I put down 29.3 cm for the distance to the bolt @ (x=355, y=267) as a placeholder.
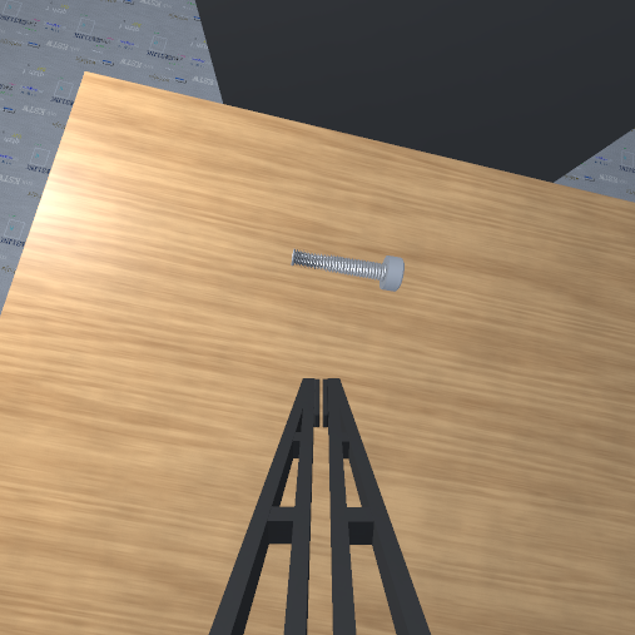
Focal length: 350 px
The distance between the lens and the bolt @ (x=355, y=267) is 37.5 cm.
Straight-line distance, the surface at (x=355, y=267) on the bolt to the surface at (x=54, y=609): 44.7 cm.
